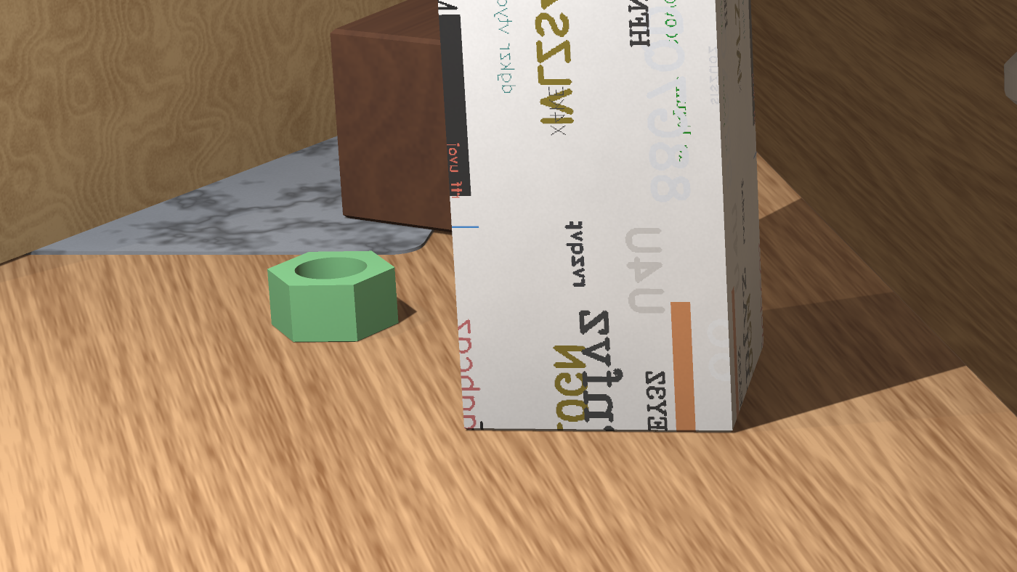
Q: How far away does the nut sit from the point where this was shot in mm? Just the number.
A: 1118
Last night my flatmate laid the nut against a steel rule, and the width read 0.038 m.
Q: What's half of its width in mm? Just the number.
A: 19
